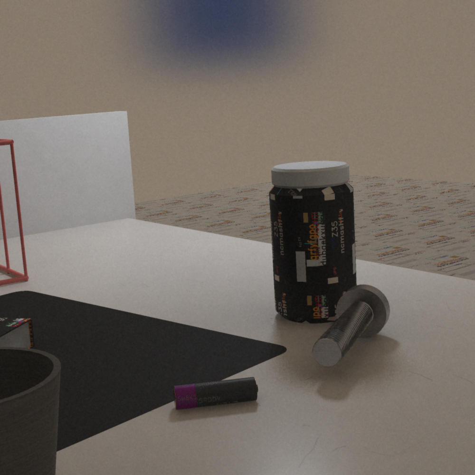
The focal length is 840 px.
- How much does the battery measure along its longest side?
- around 5 centimetres
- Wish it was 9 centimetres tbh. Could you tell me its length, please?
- Estimated 5 centimetres.
